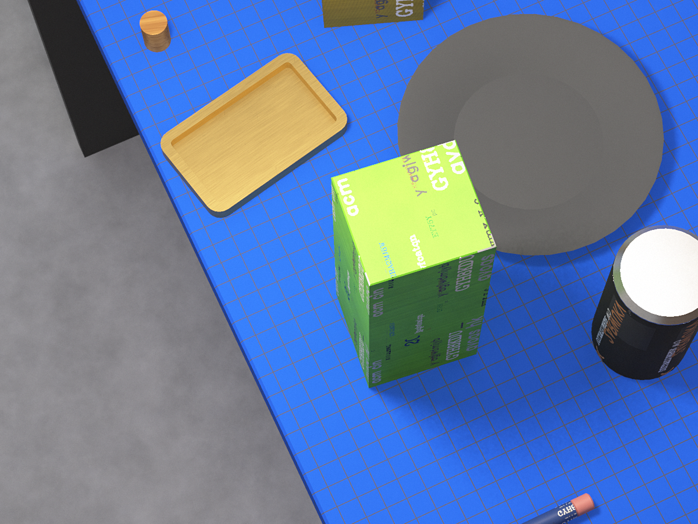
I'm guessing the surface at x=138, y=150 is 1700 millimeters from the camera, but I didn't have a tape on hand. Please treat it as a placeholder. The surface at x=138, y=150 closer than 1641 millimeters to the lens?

no

